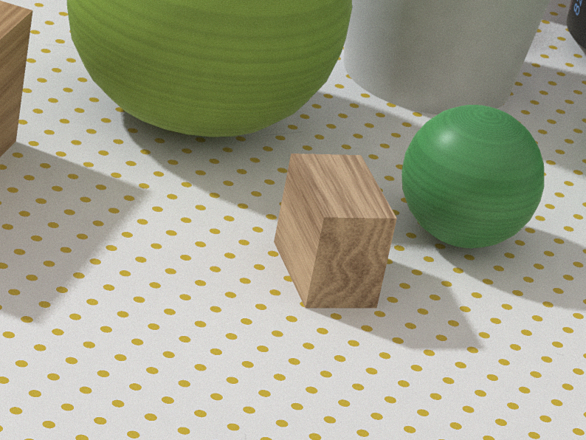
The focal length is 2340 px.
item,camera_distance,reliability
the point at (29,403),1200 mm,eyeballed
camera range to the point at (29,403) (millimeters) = 555
